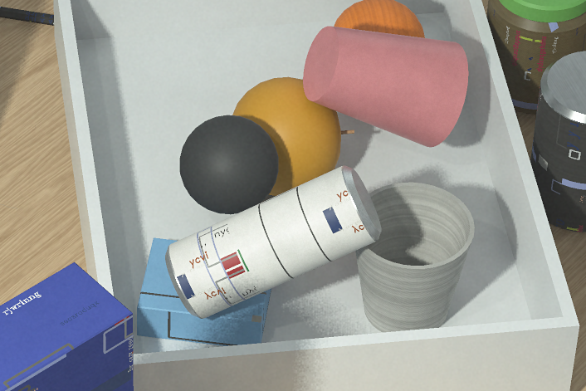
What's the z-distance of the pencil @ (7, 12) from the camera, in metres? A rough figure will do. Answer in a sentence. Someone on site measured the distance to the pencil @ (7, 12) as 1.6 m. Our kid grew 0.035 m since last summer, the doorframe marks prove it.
It's 1.6 m away.
